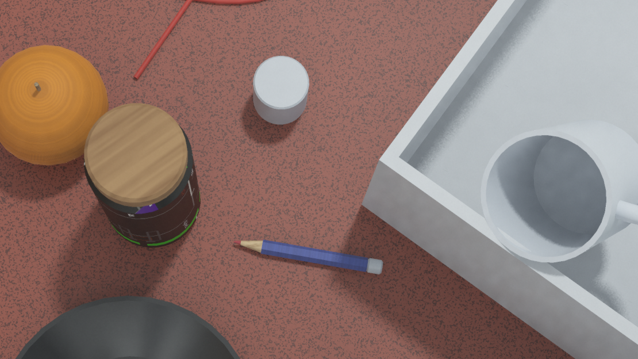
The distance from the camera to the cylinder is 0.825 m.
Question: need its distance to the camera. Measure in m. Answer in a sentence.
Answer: In camera coordinates, the cylinder has a depth of 0.825 m.

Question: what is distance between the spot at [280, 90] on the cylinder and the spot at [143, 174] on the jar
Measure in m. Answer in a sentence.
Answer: Measured point to point, the spot at [280, 90] on the cylinder and the spot at [143, 174] on the jar are 0.147 m apart.

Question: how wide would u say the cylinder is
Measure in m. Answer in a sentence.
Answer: The true width of the cylinder is 0.034 m.

